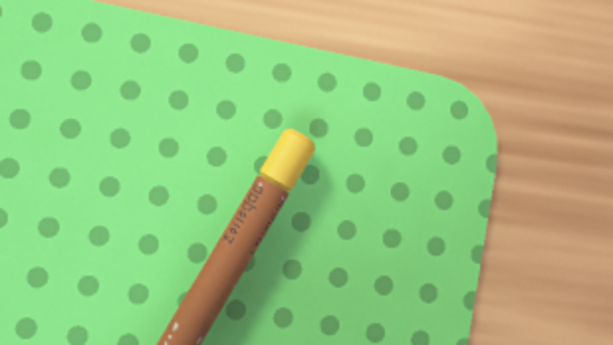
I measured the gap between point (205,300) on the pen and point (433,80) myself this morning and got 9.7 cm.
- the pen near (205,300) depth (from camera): 18.6 cm
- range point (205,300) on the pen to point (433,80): 9.7 cm
